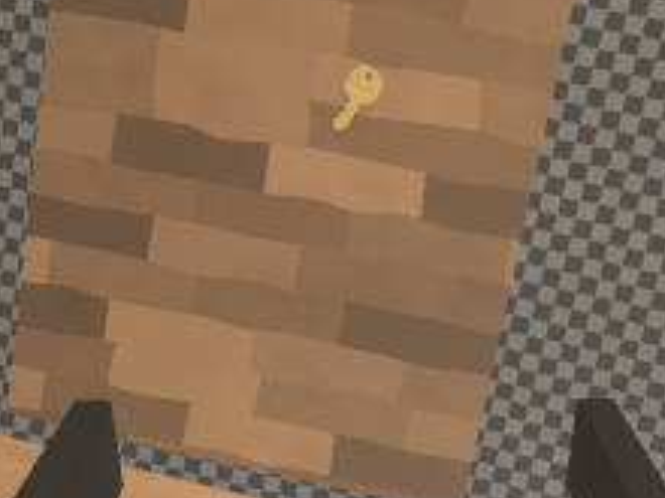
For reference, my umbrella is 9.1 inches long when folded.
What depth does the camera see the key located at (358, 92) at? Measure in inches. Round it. ~13 inches.
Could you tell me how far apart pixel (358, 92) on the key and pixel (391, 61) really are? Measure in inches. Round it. ~1 inch.
